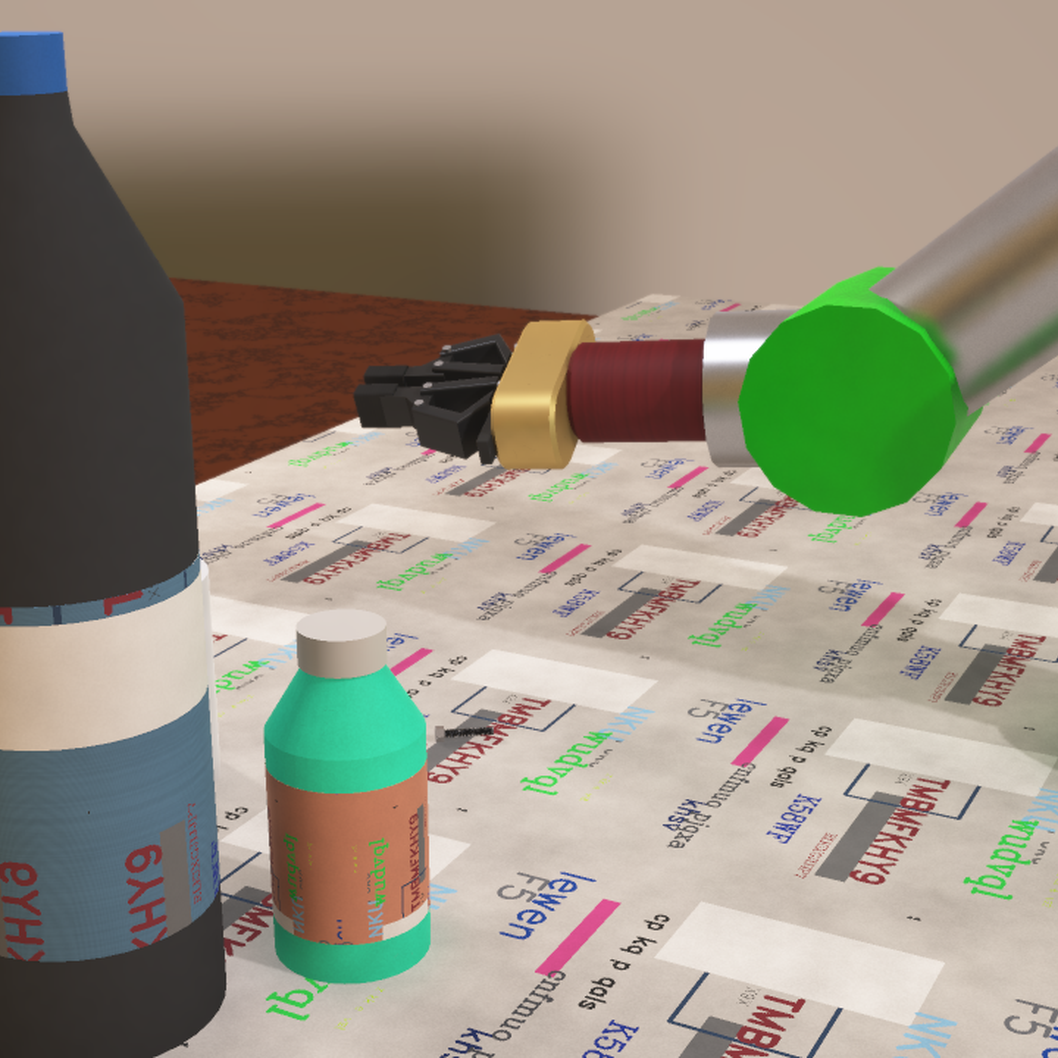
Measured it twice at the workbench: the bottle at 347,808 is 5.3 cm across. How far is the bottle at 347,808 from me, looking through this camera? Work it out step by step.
True span ≈ 5.3 cm (your figure)
Edges: (267, 799), (426, 793)
Span in pixels = √((426 − 267)² + (799 − 793)²) = 159 px
Focal length ≈ 1790 px
Distance from the camera = focal length × true span / span in pixels = 1790 × 5.3 / 159 = 59.7 cm
